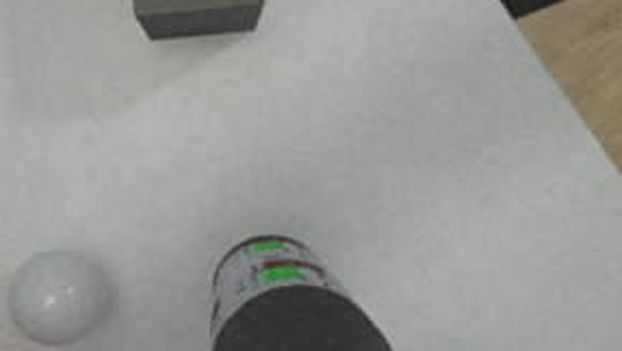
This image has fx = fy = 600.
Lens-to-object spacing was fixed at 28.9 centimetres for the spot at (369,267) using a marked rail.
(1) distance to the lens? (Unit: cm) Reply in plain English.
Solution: That's 28.9 centimetres.
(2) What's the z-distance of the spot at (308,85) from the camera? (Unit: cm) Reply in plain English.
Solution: The camera is 27.9 centimetres from the spot at (308,85).
